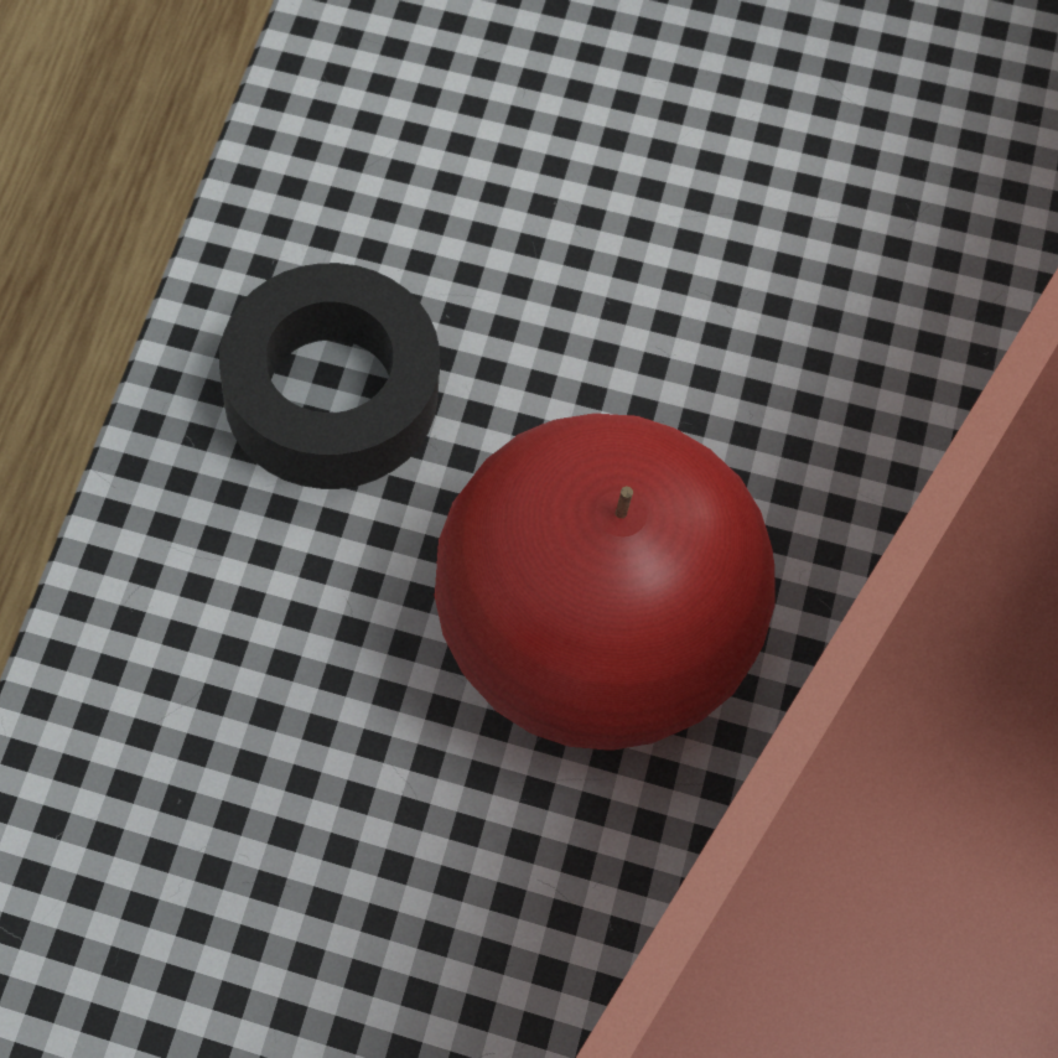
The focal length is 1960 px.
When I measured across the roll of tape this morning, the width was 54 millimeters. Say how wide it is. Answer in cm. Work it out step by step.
Actual span = 5.4 cm, as given
Answer: 5.4 cm
